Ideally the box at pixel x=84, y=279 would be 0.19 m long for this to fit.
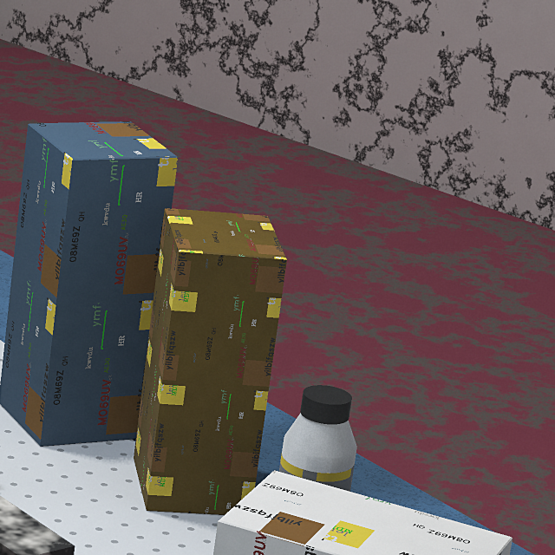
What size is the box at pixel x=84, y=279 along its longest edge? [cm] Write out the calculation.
Distance from the camera ≈ 183.3 cm
Endpoints: (70, 443), (104, 122)
Apparent size = √((104 - 70)² + (443 - 122)²) = 323 px
Focal length ≈ 2800 px
Physical size = distance from the camera · apparent size / focal length = 183.3 · 323 / 2800 = 21.1 cm
